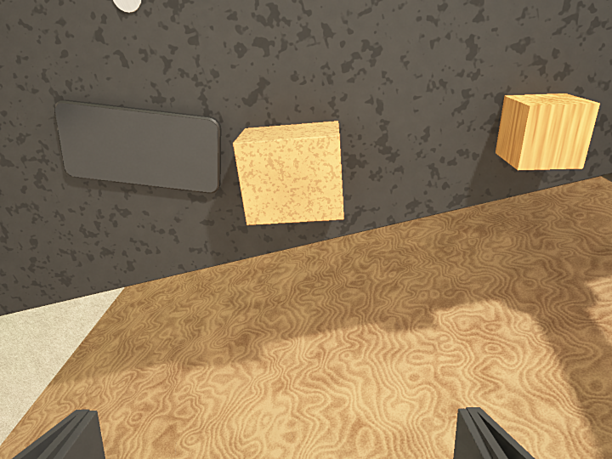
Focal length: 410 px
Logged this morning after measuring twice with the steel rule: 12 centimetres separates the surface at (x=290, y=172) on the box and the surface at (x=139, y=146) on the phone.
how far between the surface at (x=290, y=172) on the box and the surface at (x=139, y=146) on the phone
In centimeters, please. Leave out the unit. 12
